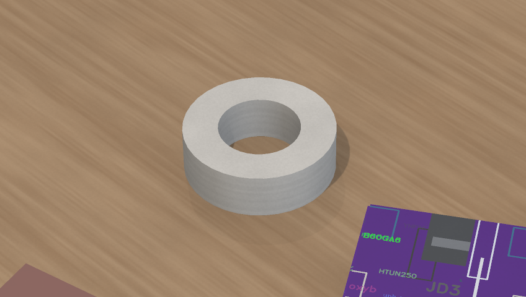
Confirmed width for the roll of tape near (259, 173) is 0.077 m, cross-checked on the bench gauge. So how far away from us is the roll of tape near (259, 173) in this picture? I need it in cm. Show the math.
Physical span: about 7.7 cm (as stated)
Edges: (183, 146), (335, 146)
Apparent span = 335 - 183 = 152 px
Focal length: about 2020 px
Distance from the camera = focal length * physical span / apparent span = 2020 * 7.7 / 152 = 102.3 cm
